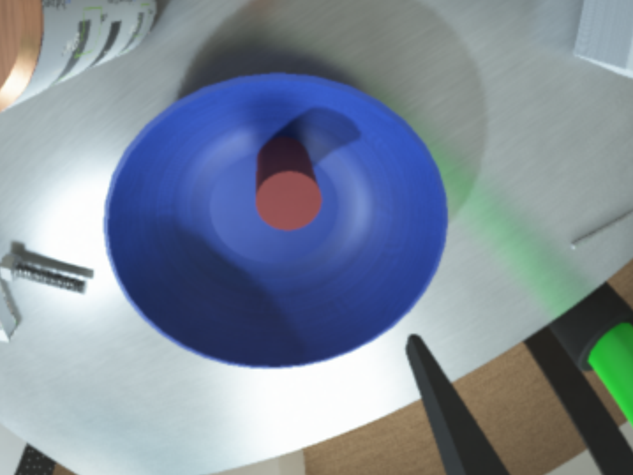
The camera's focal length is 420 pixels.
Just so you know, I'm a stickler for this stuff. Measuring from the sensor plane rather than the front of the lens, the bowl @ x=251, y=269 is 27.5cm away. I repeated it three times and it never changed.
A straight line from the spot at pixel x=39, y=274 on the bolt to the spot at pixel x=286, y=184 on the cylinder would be 20cm long.
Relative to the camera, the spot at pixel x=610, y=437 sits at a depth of 96cm.
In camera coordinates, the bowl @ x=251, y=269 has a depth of 27.5cm.
